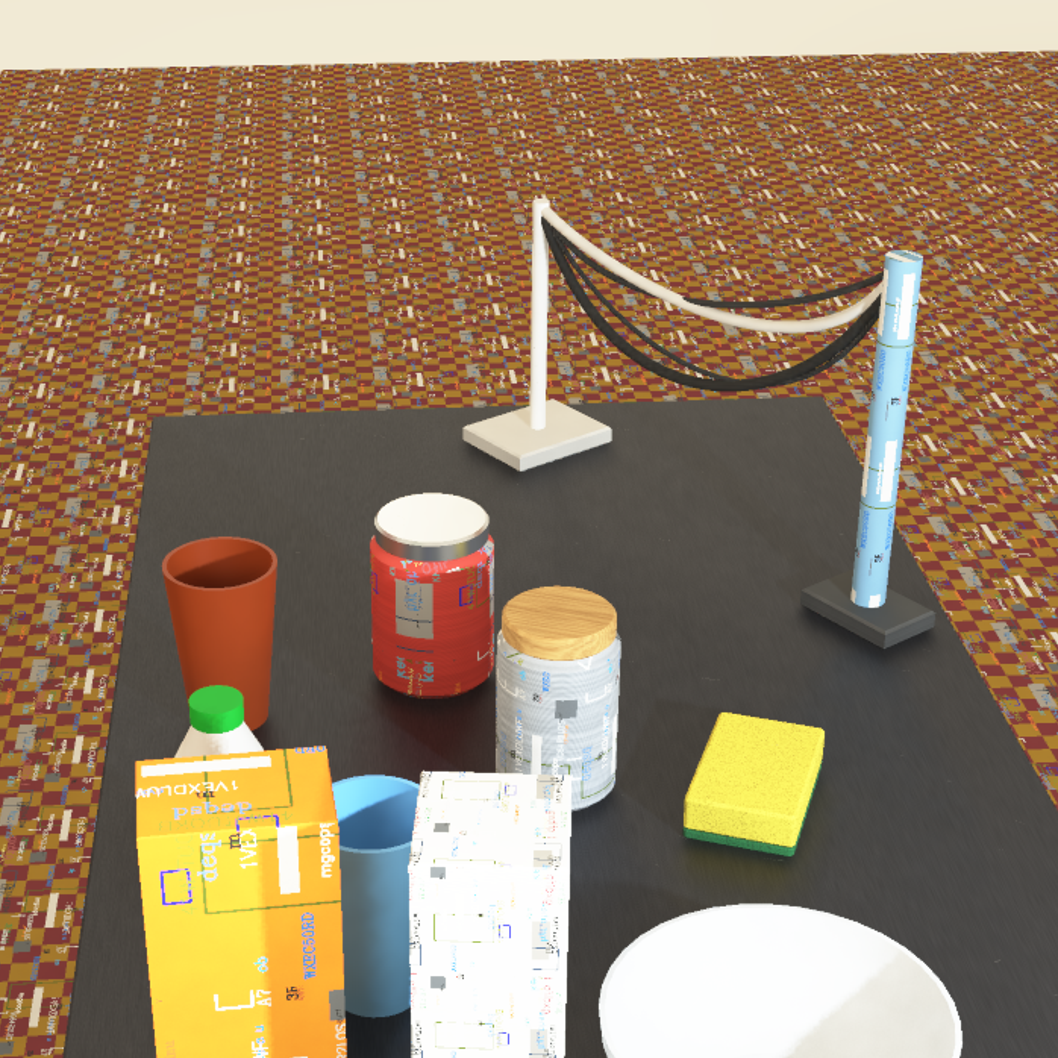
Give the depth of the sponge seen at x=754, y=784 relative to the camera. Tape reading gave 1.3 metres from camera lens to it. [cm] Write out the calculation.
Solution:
Depth ≈ 130.0 cm (given)
So the depth is 130.0 cm.
